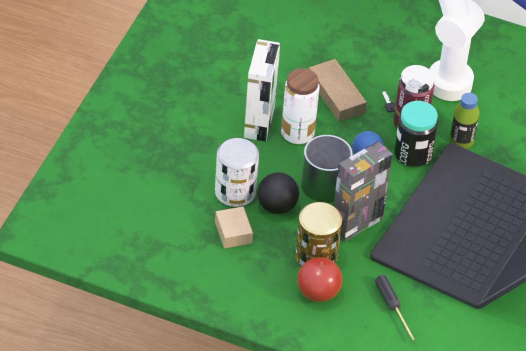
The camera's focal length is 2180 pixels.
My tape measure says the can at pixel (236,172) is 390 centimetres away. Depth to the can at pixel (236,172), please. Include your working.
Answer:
Distance ≈ 390.0 cm (as stated)
So the depth is 390.0 cm.
